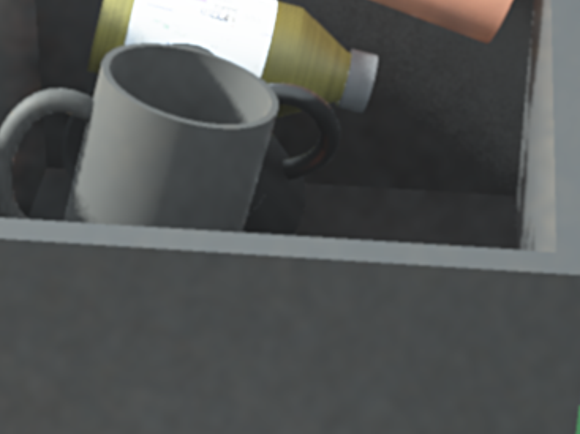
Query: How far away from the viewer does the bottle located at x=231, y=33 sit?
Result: 982mm
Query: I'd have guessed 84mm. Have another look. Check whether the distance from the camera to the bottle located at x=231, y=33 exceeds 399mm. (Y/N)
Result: Y
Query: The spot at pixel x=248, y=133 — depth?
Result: 826mm
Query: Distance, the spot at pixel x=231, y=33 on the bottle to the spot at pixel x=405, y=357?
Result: 288mm
